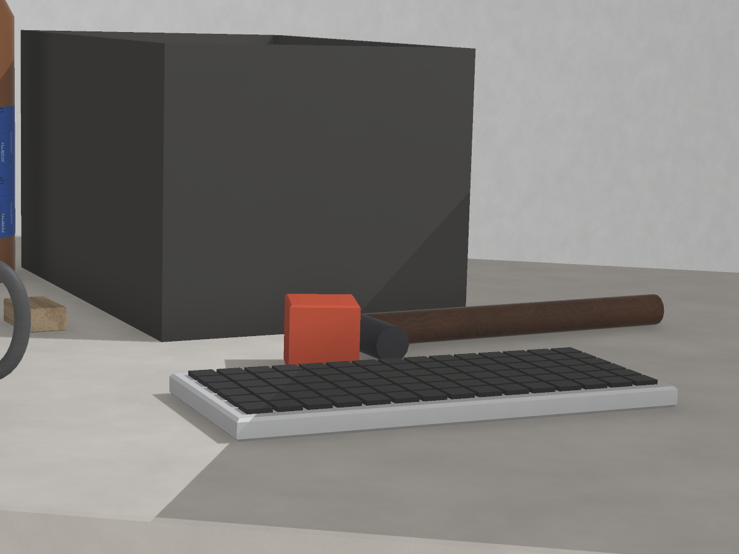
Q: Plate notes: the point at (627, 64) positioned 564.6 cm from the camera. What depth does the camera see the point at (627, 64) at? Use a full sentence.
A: Relative to the camera, the point at (627, 64) sits at a depth of 564.6 cm.
